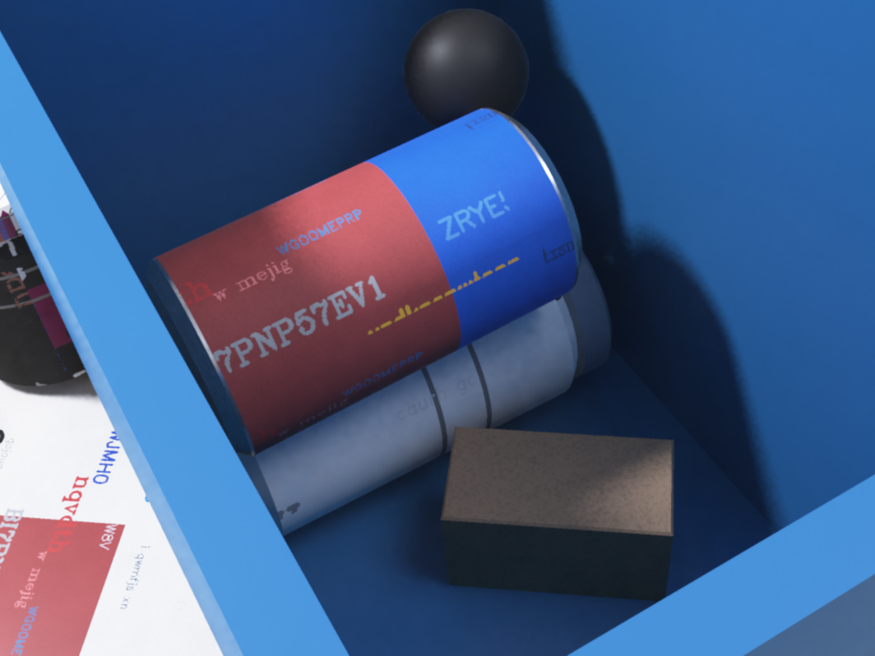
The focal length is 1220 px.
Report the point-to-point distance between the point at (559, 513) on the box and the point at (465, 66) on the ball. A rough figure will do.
0.15 metres
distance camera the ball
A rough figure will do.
0.4 metres
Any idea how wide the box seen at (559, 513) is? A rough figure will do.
0.07 metres
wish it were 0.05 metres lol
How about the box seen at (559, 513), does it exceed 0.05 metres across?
yes
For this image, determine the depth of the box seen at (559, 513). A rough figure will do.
0.39 metres
